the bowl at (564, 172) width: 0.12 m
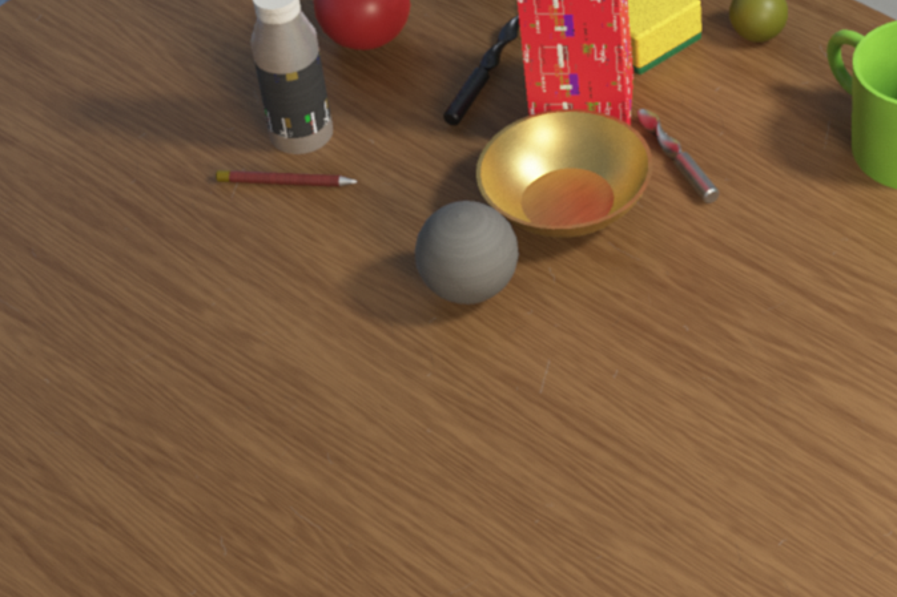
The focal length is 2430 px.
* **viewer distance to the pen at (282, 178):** 1.71 m
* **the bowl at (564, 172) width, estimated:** 0.12 m
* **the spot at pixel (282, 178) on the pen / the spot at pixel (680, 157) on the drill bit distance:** 0.28 m
